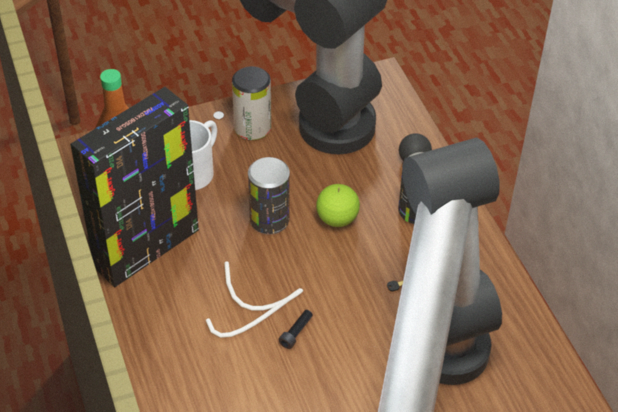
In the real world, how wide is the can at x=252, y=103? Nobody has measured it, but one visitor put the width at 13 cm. Approx. 6 cm
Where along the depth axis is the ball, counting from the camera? Approx. 205 cm
